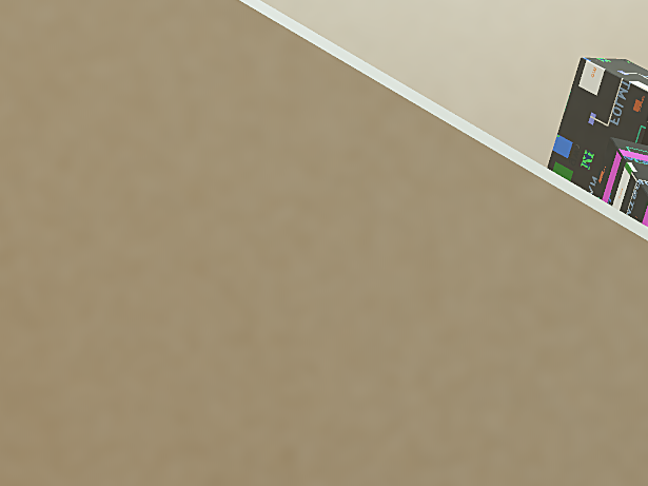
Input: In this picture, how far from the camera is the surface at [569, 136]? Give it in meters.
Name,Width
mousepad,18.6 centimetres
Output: 3.15
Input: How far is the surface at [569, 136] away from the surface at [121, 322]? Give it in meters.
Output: 0.95
